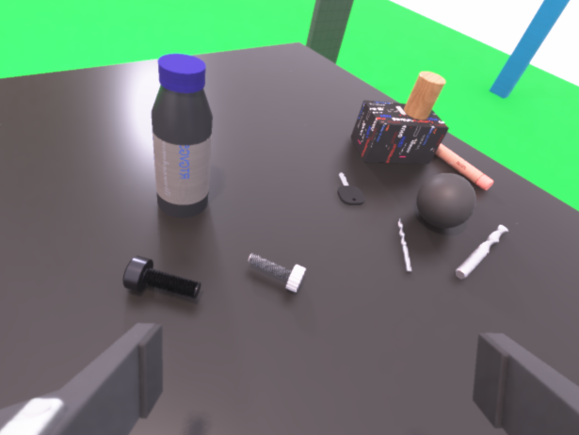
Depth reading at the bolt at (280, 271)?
27.4 centimeters
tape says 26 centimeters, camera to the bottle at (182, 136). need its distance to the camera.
26 centimeters
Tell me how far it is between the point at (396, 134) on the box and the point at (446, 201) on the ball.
11.1 centimeters
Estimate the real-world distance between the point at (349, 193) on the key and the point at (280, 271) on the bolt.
13.9 centimeters
